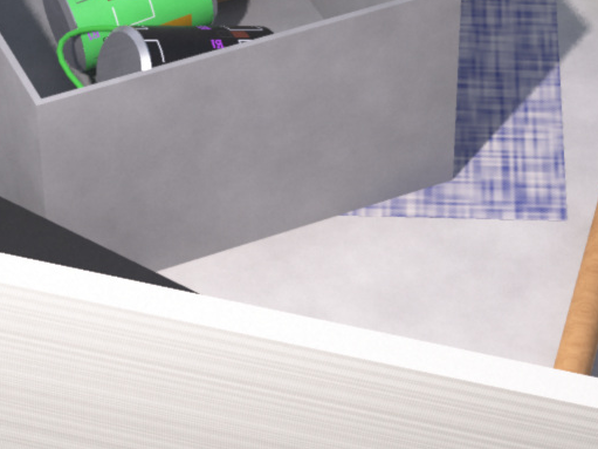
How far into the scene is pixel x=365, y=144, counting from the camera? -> approximately 1.86 meters
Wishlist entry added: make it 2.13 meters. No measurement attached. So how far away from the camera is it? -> approximately 1.86 meters
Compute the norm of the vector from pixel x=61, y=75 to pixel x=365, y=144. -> approximately 0.27 meters
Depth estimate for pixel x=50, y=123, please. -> approximately 1.73 meters
